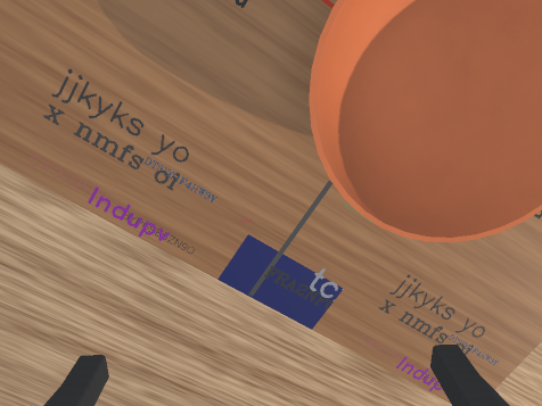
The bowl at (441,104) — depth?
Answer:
approx. 9.9 inches
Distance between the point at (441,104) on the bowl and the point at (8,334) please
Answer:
approx. 13.6 inches
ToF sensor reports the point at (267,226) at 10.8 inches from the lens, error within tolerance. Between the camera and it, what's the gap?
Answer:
10.8 inches
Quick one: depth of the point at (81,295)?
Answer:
approx. 11.2 inches
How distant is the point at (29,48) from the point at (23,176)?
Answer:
approx. 3.2 inches
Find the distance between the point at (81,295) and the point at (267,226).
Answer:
approx. 5.7 inches
